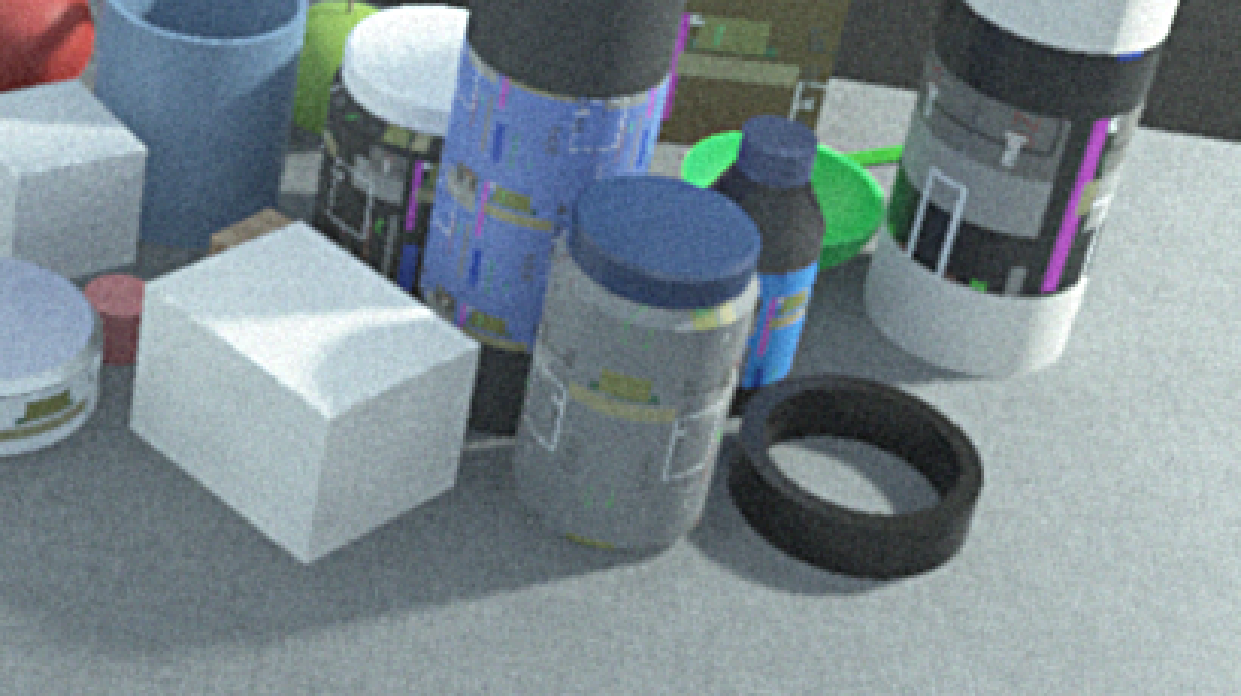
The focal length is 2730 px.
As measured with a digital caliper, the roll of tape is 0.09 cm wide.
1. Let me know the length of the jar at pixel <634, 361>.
0.135 m.
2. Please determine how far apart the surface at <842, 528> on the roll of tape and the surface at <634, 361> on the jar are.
0.112 m.
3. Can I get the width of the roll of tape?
I think there's been a mix-up: it looks like 0.09 m, not 0.09 cm.
